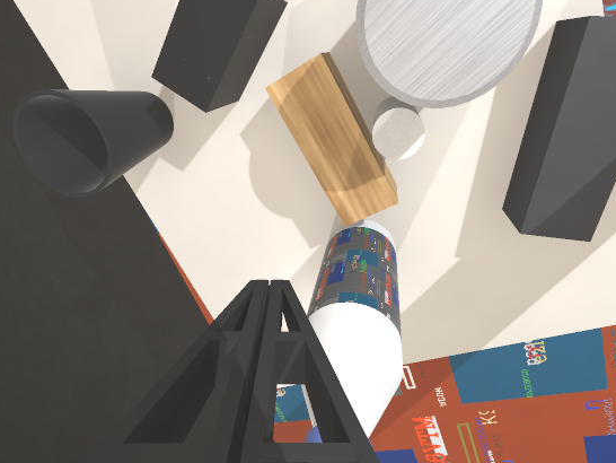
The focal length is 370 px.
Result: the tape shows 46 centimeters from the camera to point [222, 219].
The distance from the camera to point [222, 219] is 46 centimeters.
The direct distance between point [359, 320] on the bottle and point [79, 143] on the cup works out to 31.9 centimeters.
